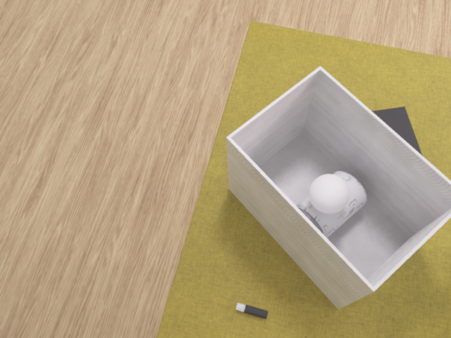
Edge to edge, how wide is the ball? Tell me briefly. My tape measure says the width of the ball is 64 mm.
The width of the ball is 64 mm.
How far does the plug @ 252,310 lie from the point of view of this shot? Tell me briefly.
The camera is separated from the plug @ 252,310 by 783 mm.
